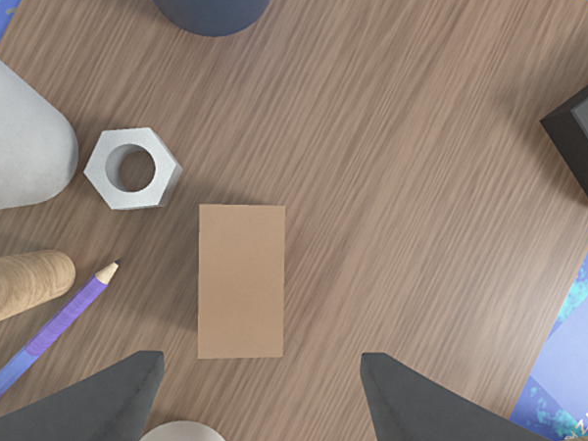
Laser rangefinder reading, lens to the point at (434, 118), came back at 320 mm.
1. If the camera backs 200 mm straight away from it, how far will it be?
520 mm.
